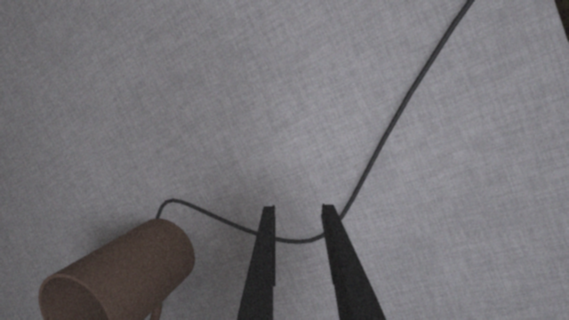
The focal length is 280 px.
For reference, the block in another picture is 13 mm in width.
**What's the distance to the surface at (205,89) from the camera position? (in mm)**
264 mm.

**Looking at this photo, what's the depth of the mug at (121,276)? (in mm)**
231 mm.

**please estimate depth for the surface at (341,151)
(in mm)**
240 mm.

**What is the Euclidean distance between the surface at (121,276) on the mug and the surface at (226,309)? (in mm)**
130 mm.

